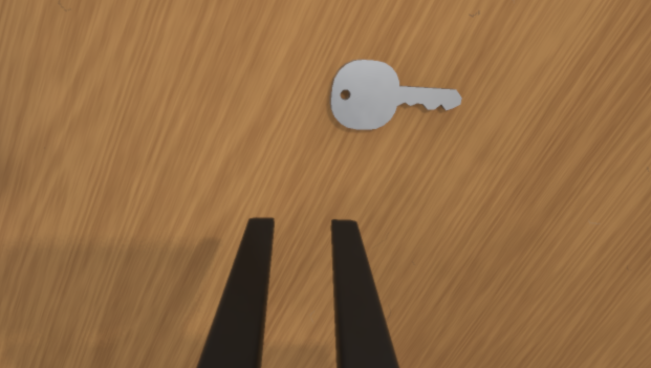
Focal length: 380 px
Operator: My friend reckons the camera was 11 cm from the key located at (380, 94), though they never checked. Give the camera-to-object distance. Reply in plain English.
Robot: 14.4 cm or so.
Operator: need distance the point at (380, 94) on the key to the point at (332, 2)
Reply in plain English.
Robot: ~3.7 cm
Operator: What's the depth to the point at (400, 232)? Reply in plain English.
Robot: It's about 17.4 cm away.
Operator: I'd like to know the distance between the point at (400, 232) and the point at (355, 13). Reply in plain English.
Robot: Roughly 9.5 cm.
